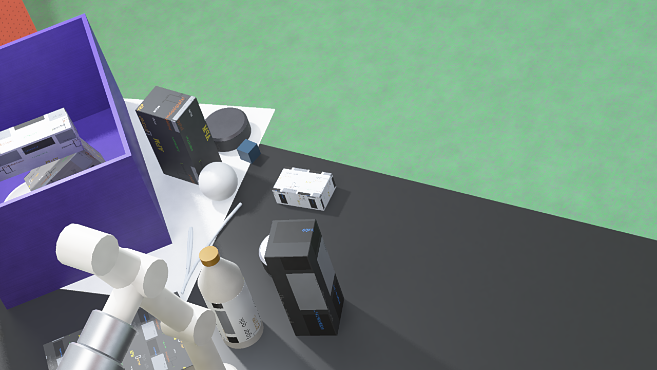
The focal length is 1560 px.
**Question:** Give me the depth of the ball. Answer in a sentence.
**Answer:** Seen from the camera, the ball lies at a depth of 8.7 ft.

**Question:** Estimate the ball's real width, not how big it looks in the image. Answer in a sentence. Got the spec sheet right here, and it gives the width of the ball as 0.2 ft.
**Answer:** The ball measures 0.2 ft across.

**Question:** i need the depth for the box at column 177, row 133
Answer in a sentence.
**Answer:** Along the camera's viewing axis, the box at column 177, row 133 is 8 ft out.

